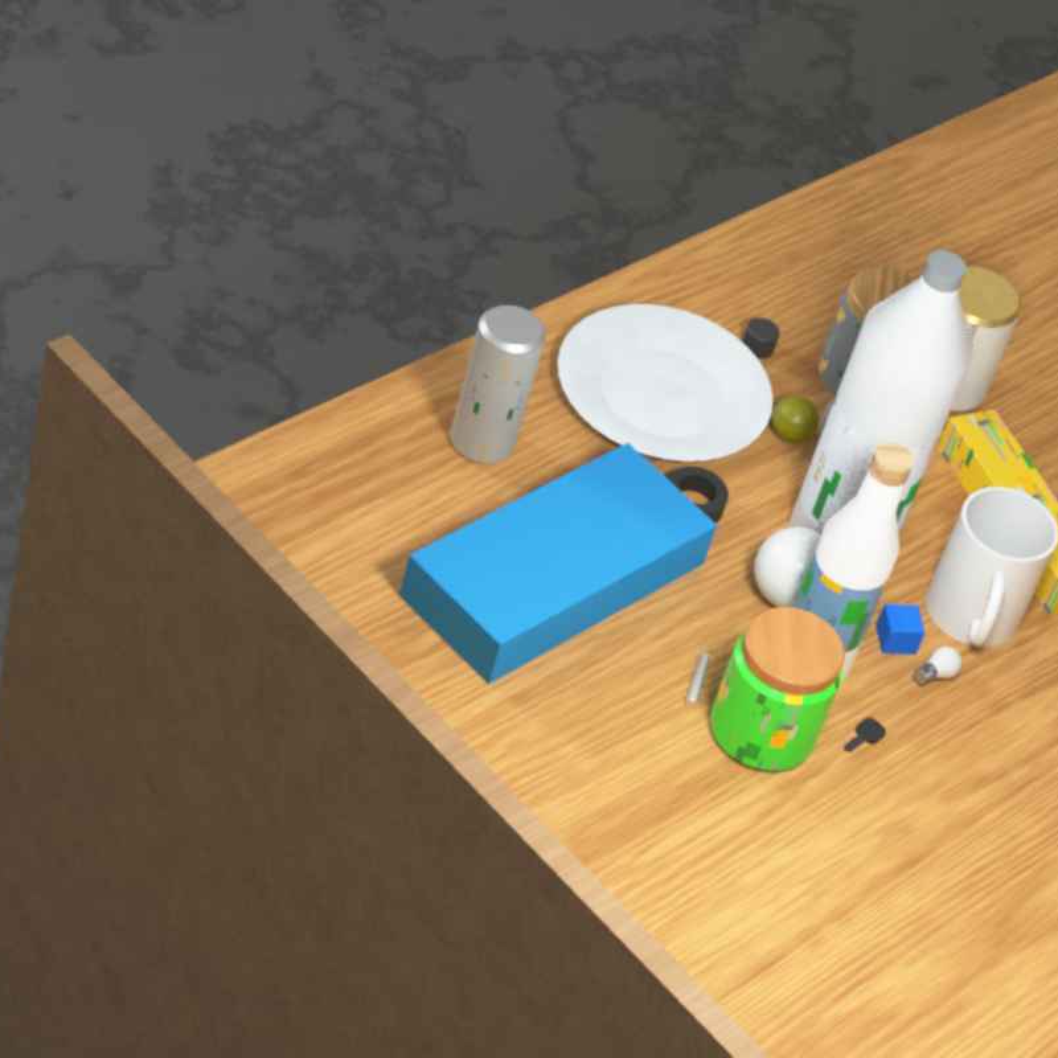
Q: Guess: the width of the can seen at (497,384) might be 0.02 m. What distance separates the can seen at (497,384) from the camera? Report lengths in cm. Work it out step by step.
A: Actual size ≈ 5.2 cm
Opposite edges: (466, 376), (530, 393)
Apparent size = √((530 - 466)² + (393 - 376)²) = 66 px
Focal length ≈ 3350 px
Distance from the camera = focal length · actual size / apparent size = 3350 · 5.2 / 66 = 263.9 cm
